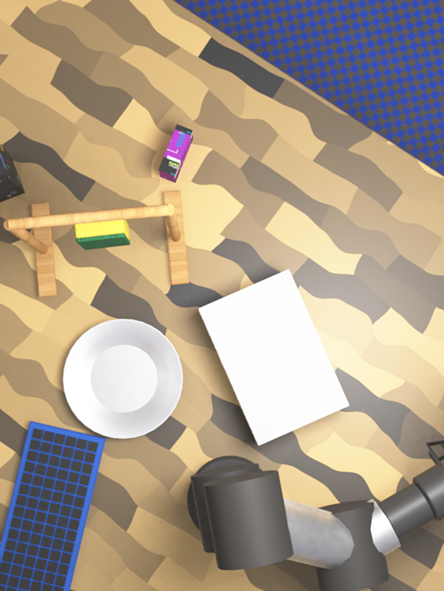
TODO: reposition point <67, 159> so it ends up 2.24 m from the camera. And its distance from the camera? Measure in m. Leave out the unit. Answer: 1.98
